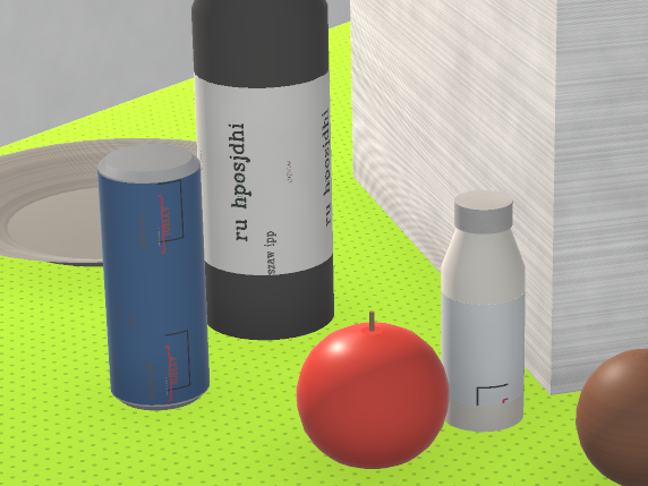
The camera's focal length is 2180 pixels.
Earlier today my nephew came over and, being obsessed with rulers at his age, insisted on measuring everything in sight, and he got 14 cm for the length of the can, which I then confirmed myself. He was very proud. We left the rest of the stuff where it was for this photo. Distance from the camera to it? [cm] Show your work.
Actual size = 14.0 cm (as stated)
Edge pixels: (148, 144), (159, 409)
Size in the image = sqrt((159 - 148)**2 + (409 - 144)**2) = 265 px
Depth = focal length * actual size / size in the image = 2180 * 14.0 / 265 = 115.2 cm
